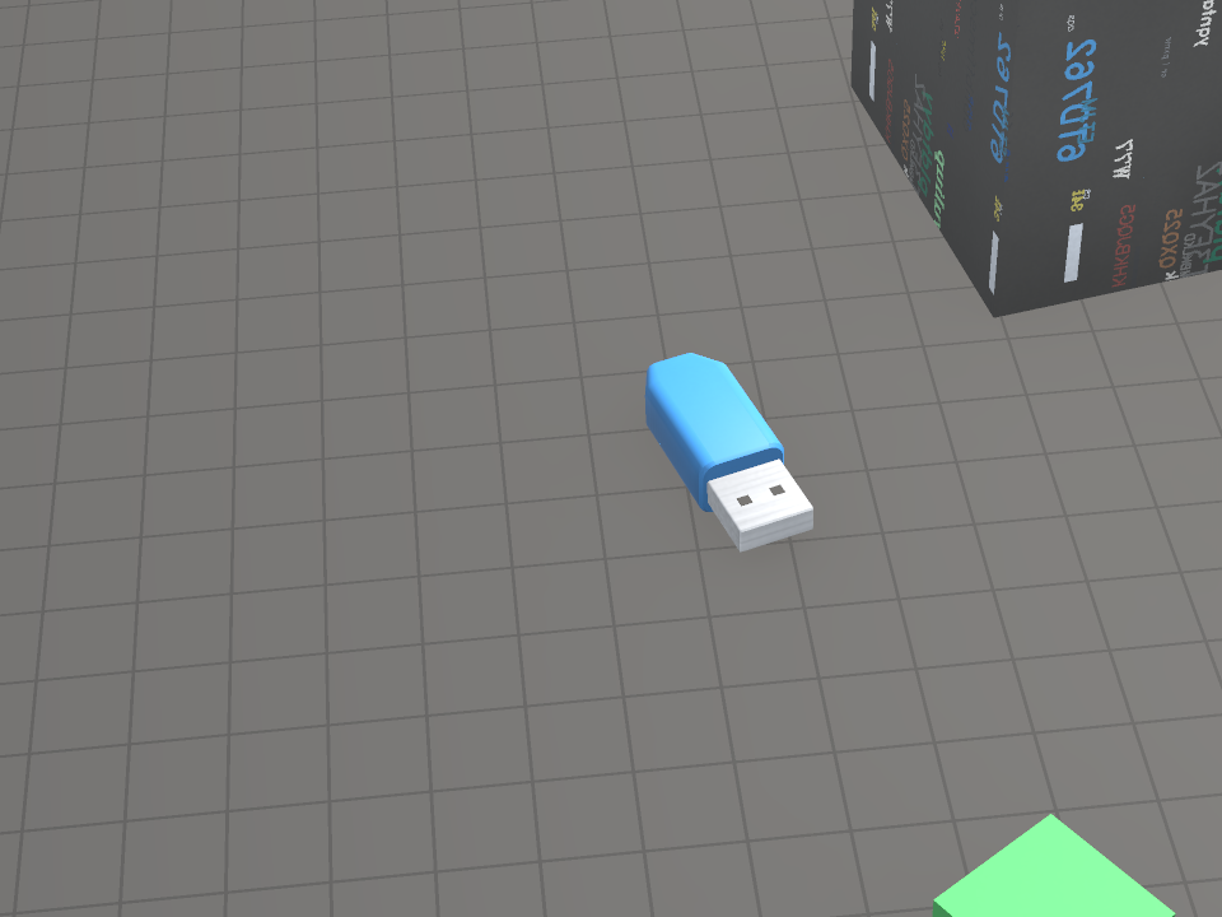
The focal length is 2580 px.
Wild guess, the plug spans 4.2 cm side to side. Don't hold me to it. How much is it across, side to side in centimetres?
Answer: 1.5 cm
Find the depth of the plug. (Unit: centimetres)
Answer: 38.5 cm
